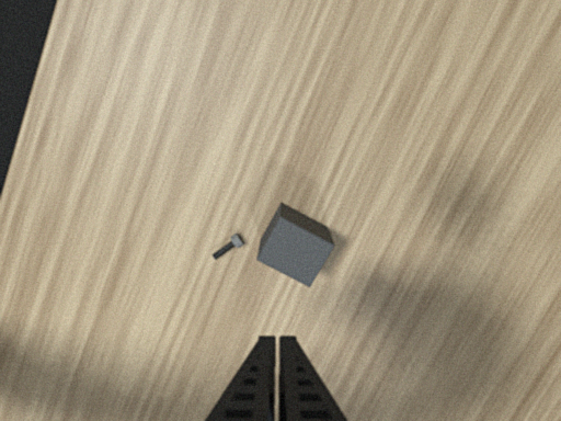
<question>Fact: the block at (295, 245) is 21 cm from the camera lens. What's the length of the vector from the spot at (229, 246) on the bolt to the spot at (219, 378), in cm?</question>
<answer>8.9 cm</answer>
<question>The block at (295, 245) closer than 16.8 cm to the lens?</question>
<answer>no</answer>
